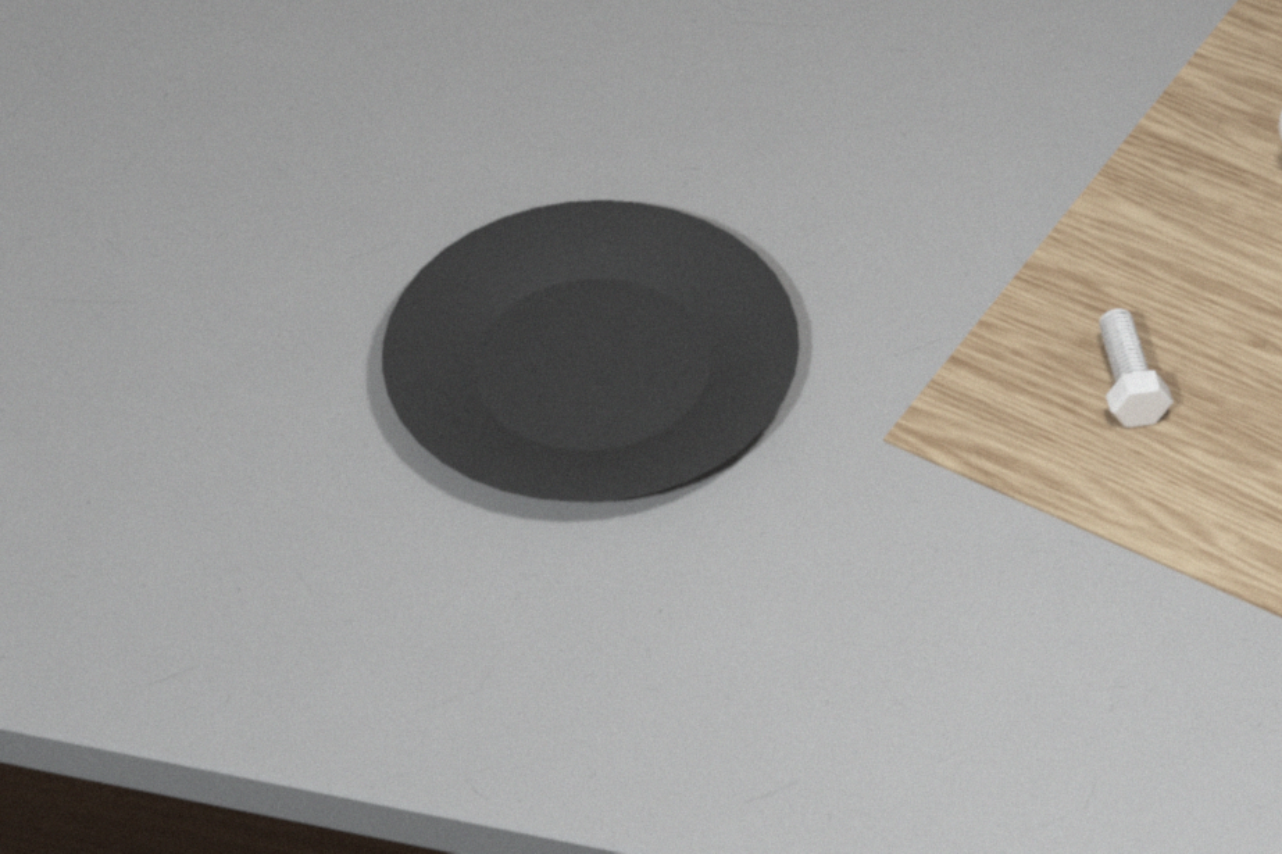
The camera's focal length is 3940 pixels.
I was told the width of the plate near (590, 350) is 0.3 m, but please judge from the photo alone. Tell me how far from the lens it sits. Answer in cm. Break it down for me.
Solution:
Physical size ≈ 18.8 cm
Edges: (382, 351), (797, 351)
Apparent size = 797 - 382 = 415 px
Depth = focal length * physical size / apparent size = 3940 * 18.8 / 415 = 178.5 cm
